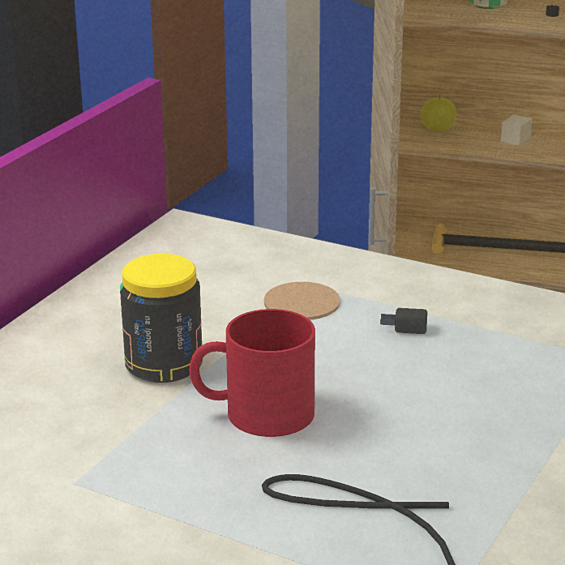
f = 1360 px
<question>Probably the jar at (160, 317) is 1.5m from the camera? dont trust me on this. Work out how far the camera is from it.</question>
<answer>It's 1.38m away.</answer>
